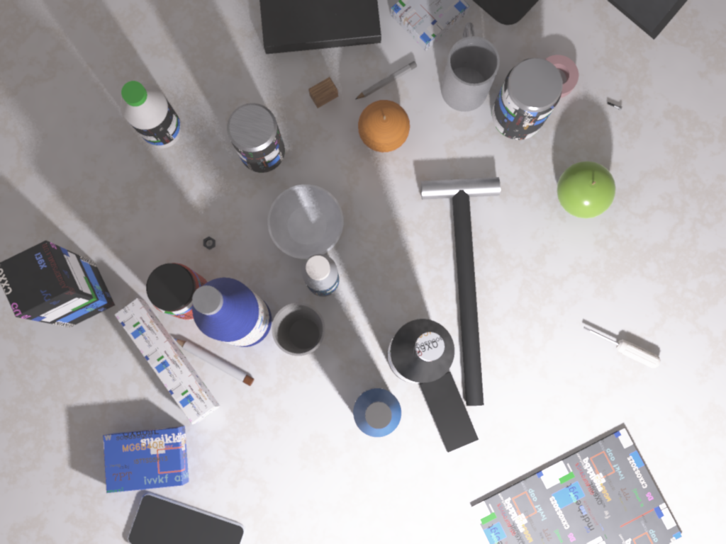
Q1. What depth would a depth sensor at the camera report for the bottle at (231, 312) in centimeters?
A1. 99 centimeters, roughly.

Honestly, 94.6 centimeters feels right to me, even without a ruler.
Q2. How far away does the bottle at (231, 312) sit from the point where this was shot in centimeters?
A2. Maybe 99 centimeters.

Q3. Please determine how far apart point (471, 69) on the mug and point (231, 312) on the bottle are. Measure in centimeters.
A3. Roughly 53.6 centimeters in a straight line.

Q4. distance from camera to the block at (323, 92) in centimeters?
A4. 123 centimeters or so.

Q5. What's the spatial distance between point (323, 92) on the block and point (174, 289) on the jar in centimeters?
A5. Straight line: 35.7 centimeters.

